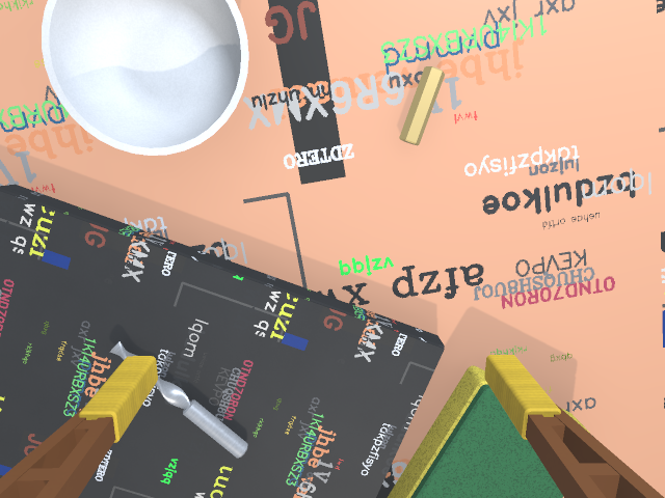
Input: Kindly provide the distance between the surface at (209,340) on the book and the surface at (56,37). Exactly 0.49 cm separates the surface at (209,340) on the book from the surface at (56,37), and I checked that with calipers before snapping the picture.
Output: That 0.49 cm doesn't fit this picture. I'd estimate 14.2 cm.
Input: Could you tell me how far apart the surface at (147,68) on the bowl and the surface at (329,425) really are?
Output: 18.9 cm
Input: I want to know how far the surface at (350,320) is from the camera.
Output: 22.4 cm
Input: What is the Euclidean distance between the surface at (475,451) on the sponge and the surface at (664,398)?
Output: 11.5 cm
